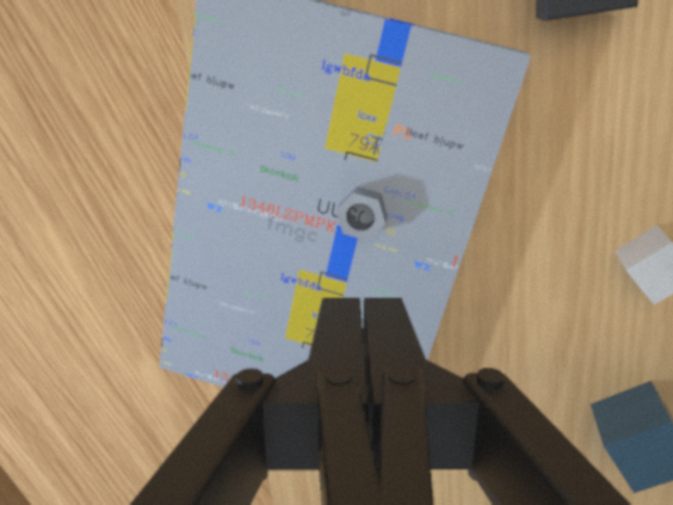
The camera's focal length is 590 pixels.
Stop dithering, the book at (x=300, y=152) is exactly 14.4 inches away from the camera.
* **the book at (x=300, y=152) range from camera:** 14.4 inches
